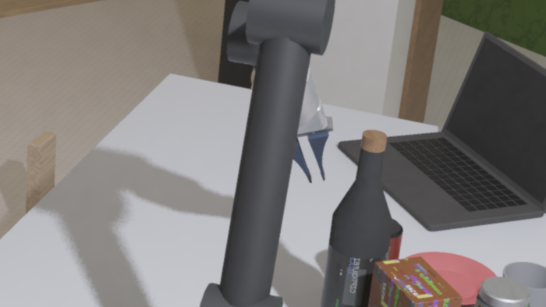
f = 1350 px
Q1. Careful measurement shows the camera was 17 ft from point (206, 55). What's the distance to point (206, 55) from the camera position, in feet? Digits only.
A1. 17

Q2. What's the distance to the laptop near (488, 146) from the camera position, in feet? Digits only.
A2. 7.6

